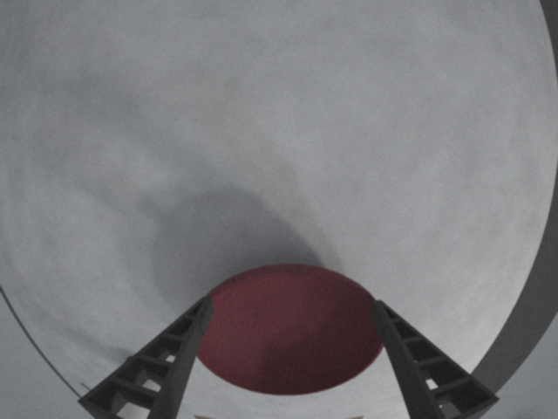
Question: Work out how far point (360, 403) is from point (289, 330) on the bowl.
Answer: Around 23.4 cm, point to point.

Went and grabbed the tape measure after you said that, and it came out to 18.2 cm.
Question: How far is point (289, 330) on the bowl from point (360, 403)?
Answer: It comes to 18.2 cm.

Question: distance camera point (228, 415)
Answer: The depth is 21.9 cm.

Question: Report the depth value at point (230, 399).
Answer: The camera is 20.1 cm from point (230, 399).

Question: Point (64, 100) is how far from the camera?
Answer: The depth is 10.5 cm.

